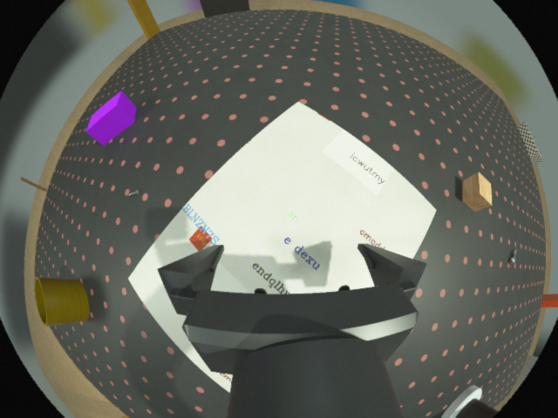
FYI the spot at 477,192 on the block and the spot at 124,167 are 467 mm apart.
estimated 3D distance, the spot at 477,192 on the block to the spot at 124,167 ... 467 mm.
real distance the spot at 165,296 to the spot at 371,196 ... 232 mm.
